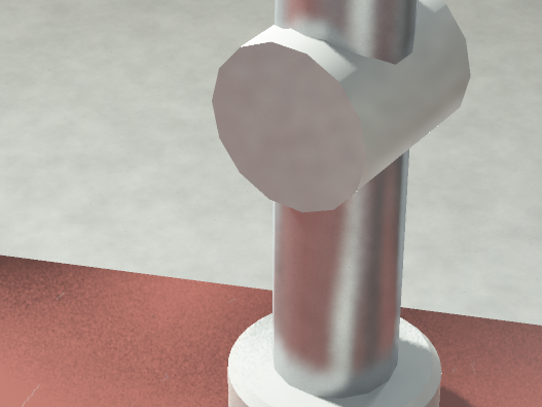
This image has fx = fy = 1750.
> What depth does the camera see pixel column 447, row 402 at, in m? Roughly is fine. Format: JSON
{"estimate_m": 0.79}
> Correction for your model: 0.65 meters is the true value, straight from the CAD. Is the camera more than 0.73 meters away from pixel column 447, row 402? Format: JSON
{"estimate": false}
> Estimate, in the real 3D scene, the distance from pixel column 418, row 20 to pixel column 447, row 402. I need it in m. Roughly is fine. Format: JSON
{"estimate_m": 0.16}
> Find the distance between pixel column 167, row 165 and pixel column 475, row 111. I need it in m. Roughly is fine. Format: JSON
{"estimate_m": 0.44}
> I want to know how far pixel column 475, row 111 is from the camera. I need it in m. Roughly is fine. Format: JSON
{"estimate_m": 2.38}
